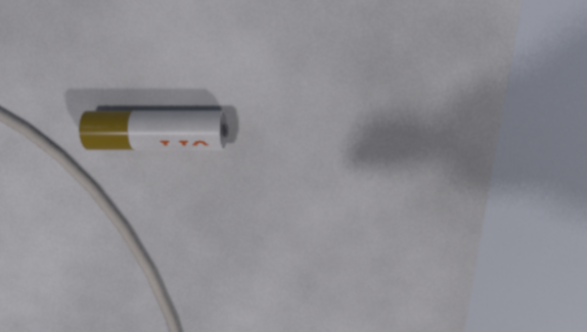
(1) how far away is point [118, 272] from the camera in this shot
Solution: About 24.9 cm.
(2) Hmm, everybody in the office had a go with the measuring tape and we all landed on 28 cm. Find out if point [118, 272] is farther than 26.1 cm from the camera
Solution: Yes.
